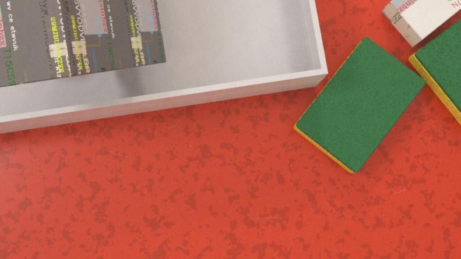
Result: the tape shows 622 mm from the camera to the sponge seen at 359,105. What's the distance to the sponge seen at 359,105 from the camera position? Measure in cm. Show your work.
Depth = 62.2 cm (given)
So the depth is 62.2 cm.
